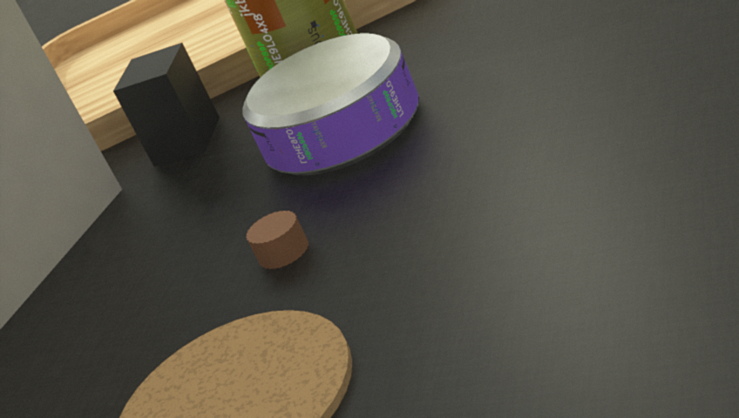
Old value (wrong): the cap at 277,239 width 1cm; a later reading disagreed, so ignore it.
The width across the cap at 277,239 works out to 2cm.
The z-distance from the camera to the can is 57cm.
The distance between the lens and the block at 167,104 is 65cm.
